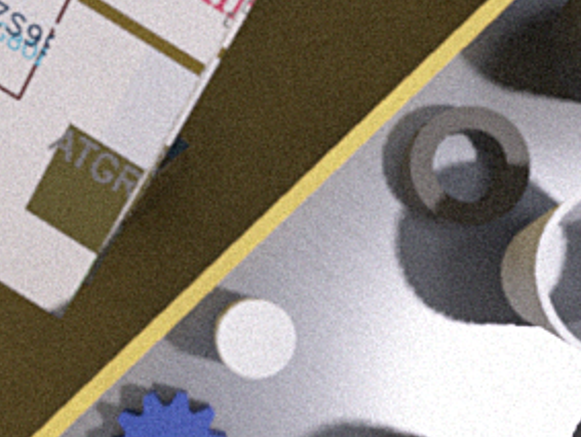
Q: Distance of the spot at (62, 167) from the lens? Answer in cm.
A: 31.8 cm
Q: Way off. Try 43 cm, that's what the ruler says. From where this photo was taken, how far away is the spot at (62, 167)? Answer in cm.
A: 43 cm
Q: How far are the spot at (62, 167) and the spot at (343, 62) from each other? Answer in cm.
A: 25.3 cm
